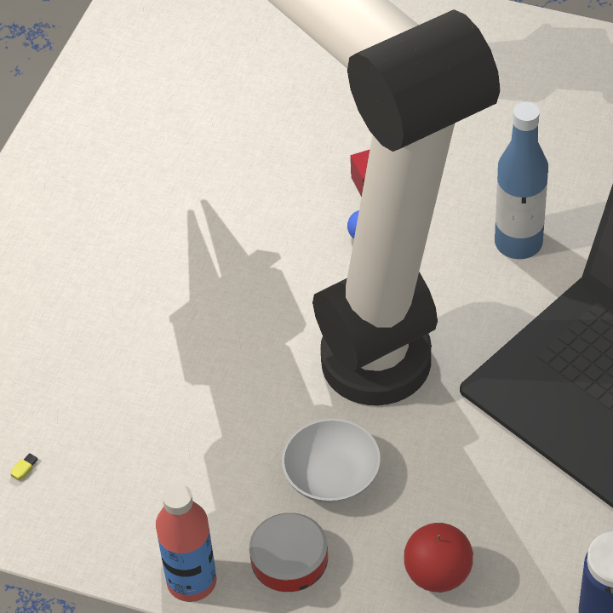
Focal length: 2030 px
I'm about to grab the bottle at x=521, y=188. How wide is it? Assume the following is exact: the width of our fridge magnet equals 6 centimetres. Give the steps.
Depth: about 240.2 cm
Opposite edges: (497, 179), (546, 181)
Apparent size = sqrt((546 - 497)^2 + (181 - 179)^2) = 49 px
Physical size = depth * apparent size / focal length = 240.2 * 49 / 2030 = 5.8 cm
